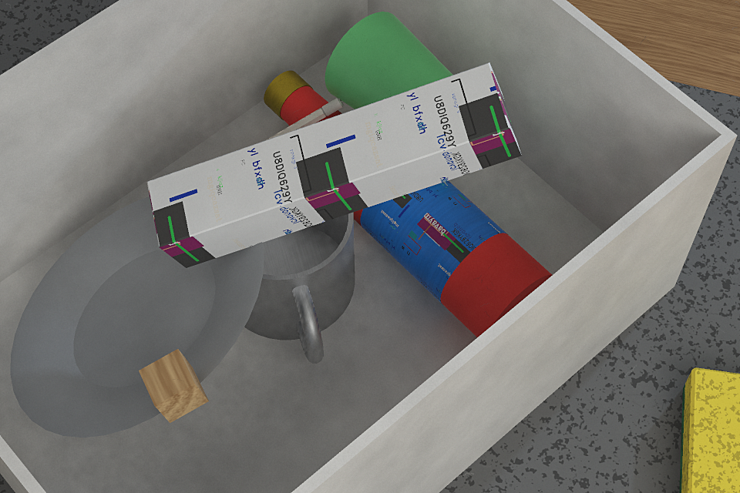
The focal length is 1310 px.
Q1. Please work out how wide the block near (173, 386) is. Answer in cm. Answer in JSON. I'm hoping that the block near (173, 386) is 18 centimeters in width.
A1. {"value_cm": 2.5}

